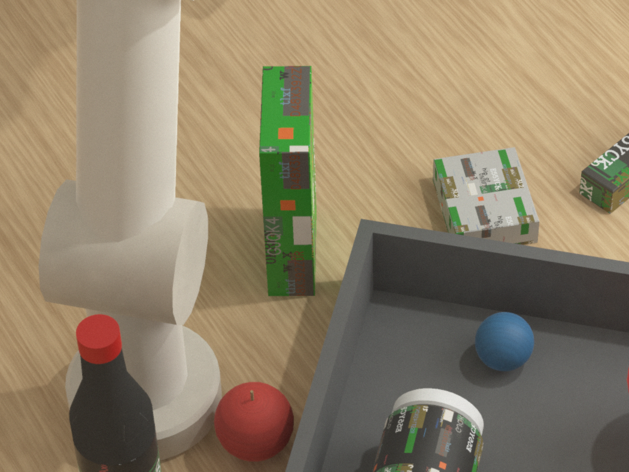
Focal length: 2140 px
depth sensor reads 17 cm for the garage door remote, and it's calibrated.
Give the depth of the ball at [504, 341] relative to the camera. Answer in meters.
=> 1.68
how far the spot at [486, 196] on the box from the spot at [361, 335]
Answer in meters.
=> 0.17
